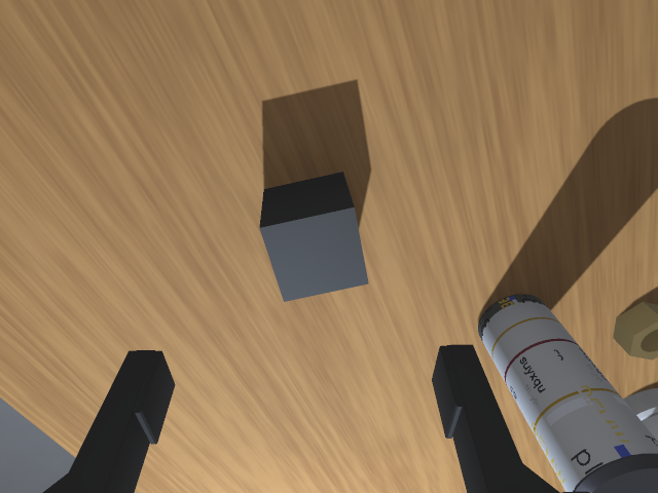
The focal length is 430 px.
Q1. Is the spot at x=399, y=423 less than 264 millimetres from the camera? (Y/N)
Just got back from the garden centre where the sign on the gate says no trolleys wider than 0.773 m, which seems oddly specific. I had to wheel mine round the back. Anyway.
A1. N

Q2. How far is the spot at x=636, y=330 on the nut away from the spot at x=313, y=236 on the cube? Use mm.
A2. 269 millimetres

